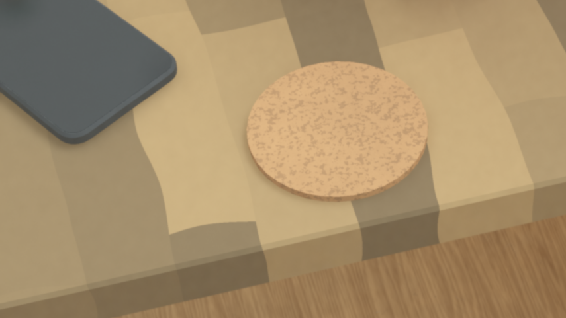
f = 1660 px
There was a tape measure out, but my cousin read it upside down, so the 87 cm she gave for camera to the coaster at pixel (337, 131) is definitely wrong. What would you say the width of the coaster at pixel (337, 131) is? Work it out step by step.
Distance from the camera ~ 82.9 cm
Edge pixels: (247, 131), (427, 131)
Size in pixels = 427 - 247 = 180 px
True size = distance from the camera * size in pixels / focal length = 82.9 * 180 / 1660 = 9.0 cm
